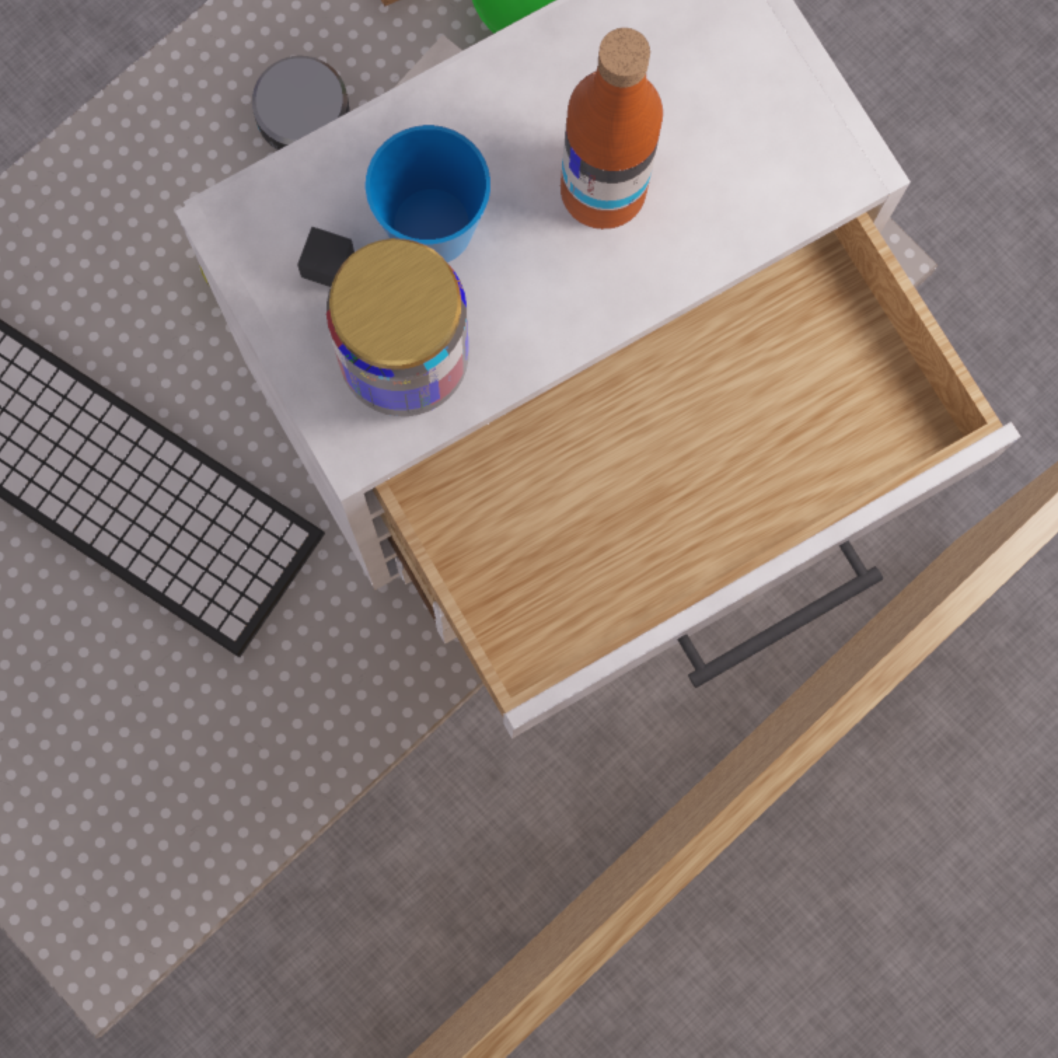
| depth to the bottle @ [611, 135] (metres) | 1.25 |
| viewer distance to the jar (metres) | 1.25 |
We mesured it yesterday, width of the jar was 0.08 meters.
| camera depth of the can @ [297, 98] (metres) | 1.72 |
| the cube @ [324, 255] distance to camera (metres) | 1.3 |
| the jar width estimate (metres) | 0.08 |
